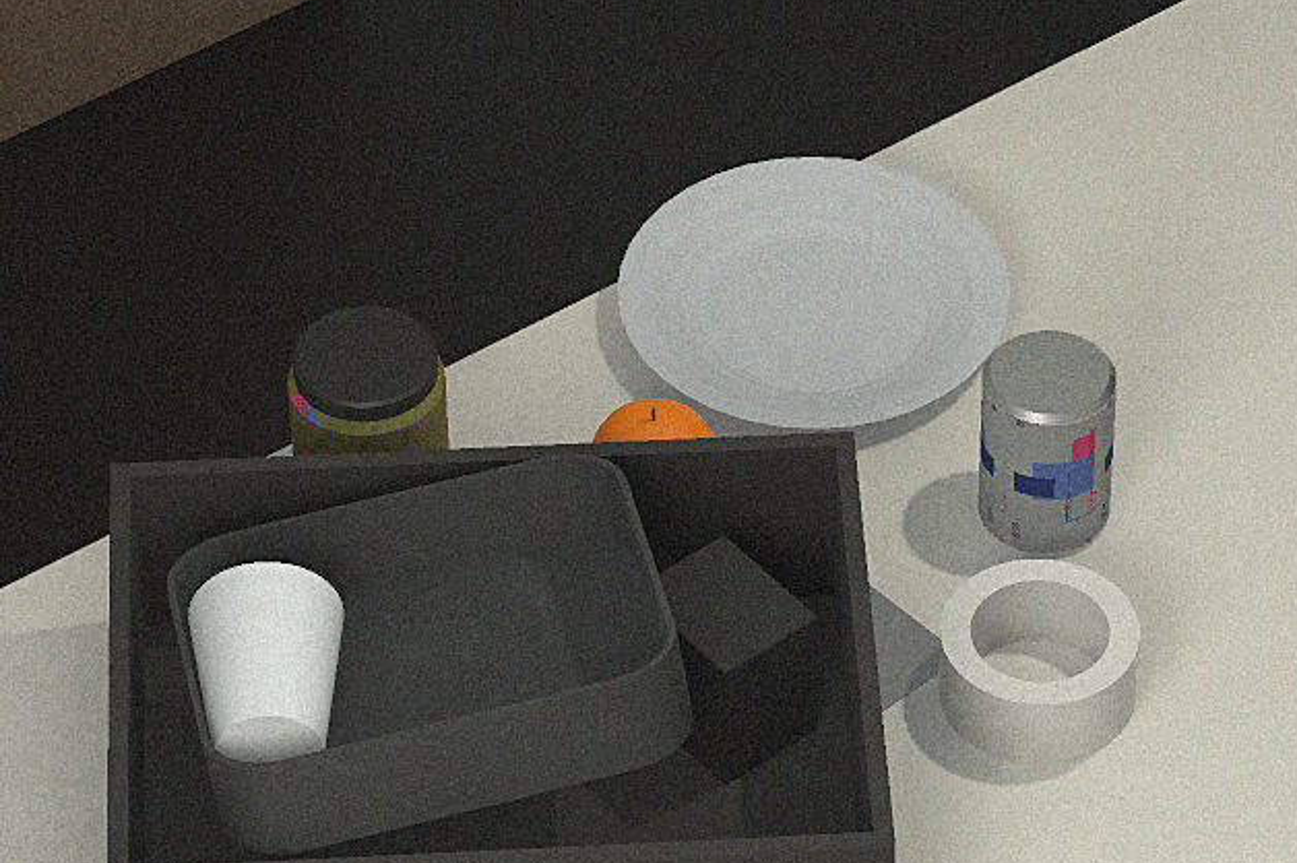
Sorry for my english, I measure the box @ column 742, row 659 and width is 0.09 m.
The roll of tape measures 0.13 m across.
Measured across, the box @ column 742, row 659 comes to 0.09 m.
